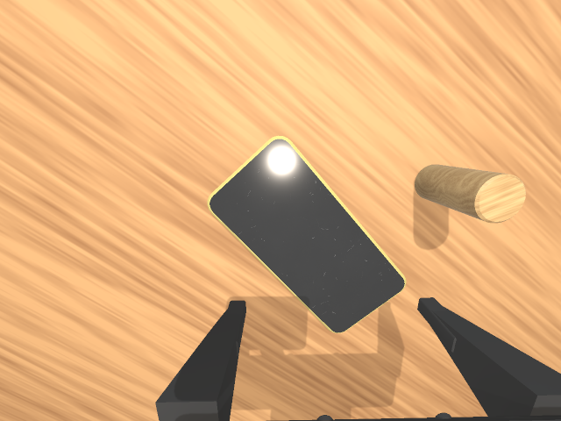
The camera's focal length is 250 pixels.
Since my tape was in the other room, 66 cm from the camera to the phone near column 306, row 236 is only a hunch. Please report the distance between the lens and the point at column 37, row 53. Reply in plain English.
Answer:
The point at column 37, row 53 has a depth from the camera of 15 cm.
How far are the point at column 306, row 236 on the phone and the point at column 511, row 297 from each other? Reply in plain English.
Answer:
Taking depth into account, the point at column 306, row 236 on the phone and the point at column 511, row 297 are 18.1 cm apart.
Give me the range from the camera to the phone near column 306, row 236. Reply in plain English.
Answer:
Relative to the camera, the phone near column 306, row 236 sits at a depth of 17.6 cm.
